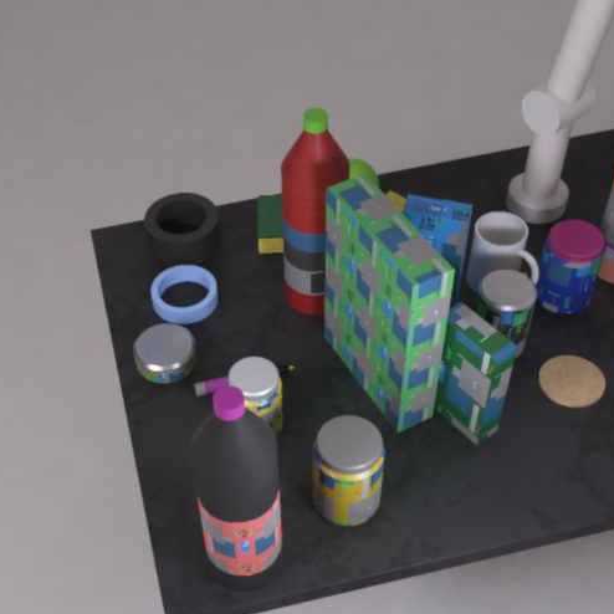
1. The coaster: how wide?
0.09 m
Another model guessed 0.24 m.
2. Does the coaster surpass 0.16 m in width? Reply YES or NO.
NO
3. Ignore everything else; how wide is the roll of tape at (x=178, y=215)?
0.11 m
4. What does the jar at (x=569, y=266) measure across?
0.08 m
